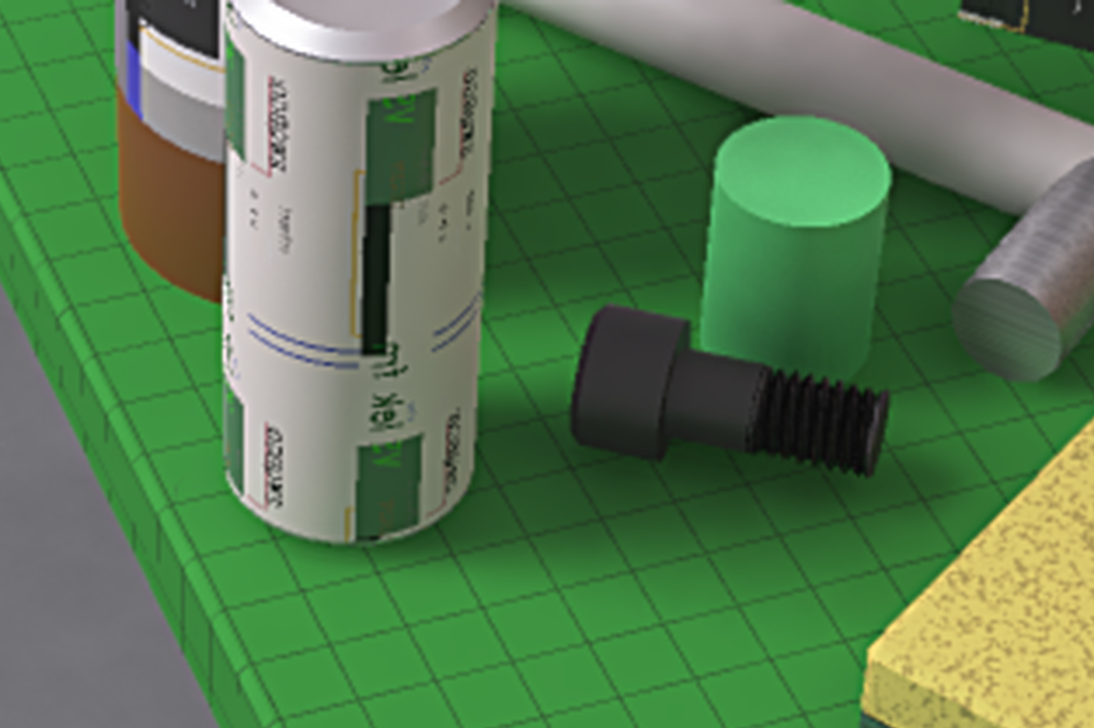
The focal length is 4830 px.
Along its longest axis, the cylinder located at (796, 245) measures 5 cm.
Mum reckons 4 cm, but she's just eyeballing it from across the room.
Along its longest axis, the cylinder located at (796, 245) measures 5 cm.
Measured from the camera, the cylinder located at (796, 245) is 102 cm away.
